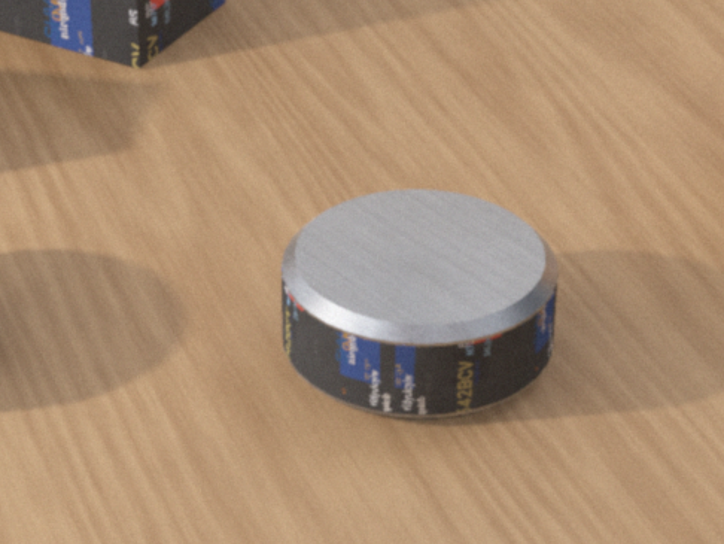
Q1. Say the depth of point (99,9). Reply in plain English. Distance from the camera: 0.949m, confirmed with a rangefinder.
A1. The stated value is 0.949m.

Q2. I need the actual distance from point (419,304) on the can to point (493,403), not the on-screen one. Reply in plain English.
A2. 0.04m

